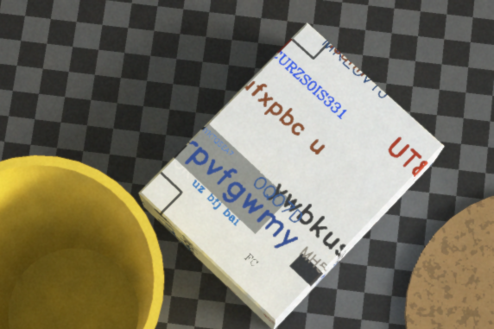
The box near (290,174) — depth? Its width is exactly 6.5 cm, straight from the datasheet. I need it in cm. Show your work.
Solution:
True size = 6.5 cm (your figure)
Endpoints: (204, 263), (375, 83)
Size in pixels = sqrt((375 - 204)^2 + (263 - 83)^2) = 248 px
Focal length ≈ 1240 px
Depth = focal length * true size / size in pixels = 1240 * 6.5 / 248 = 32.5 cm
